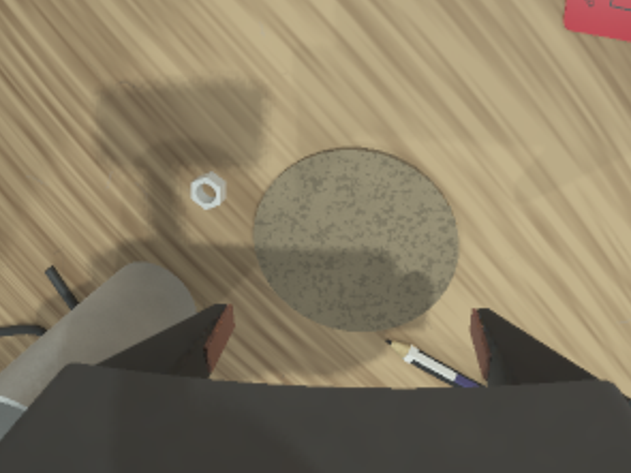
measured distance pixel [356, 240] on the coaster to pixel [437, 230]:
3.3cm
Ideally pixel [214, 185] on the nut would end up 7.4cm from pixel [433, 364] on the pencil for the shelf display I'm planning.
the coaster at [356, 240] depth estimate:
21.1cm
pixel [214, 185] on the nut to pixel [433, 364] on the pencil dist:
12.5cm
